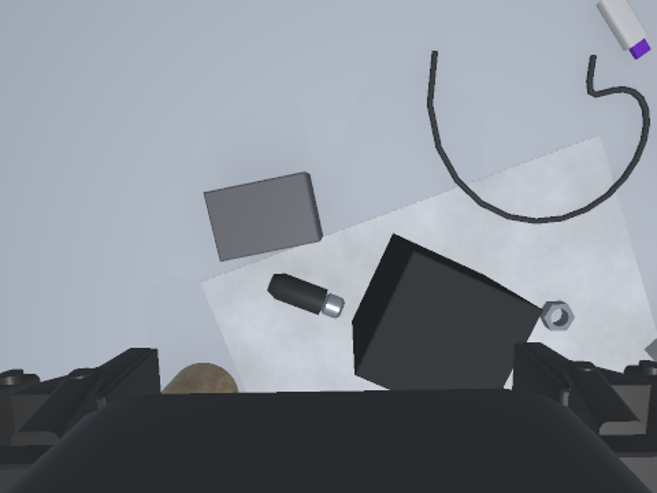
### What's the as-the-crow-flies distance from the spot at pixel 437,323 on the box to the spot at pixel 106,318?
240 mm

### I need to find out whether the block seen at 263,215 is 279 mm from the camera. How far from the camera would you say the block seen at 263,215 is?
275 mm

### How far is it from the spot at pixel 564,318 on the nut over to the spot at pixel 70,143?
366 mm

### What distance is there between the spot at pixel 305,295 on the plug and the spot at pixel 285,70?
153 mm

